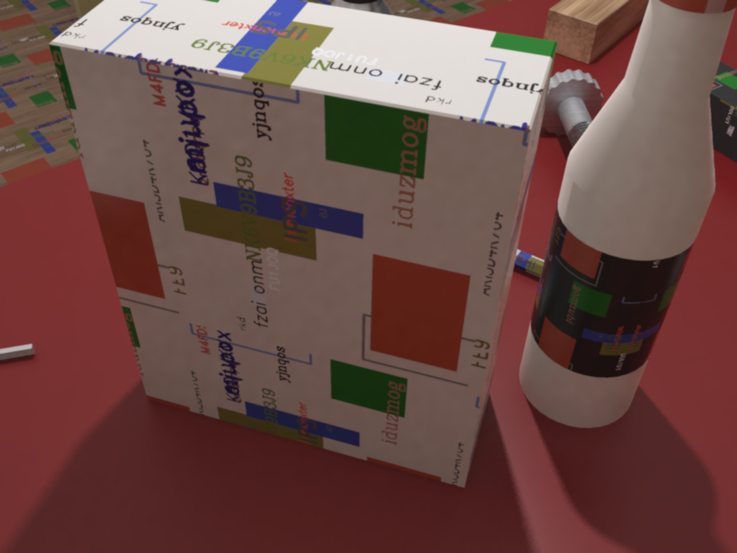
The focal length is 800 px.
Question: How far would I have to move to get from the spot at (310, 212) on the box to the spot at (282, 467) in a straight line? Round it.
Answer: roughly 0.15 m

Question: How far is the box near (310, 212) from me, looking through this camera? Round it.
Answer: roughly 0.29 m

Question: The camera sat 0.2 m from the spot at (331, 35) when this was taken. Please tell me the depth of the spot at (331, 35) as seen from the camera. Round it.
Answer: 0.2 m

